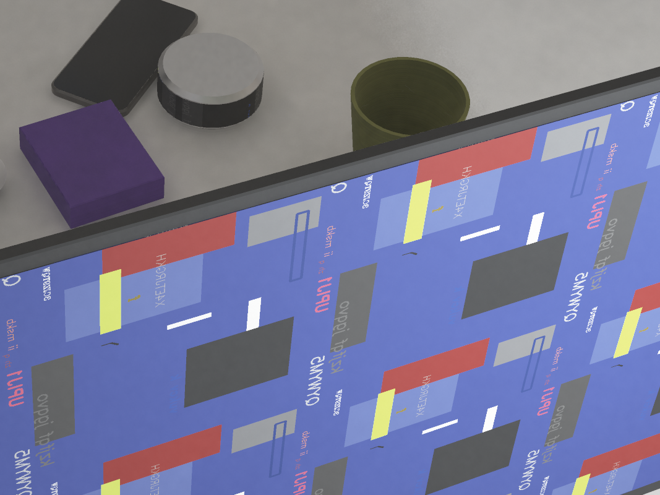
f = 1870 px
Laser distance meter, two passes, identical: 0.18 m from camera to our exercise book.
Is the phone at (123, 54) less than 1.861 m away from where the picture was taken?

yes

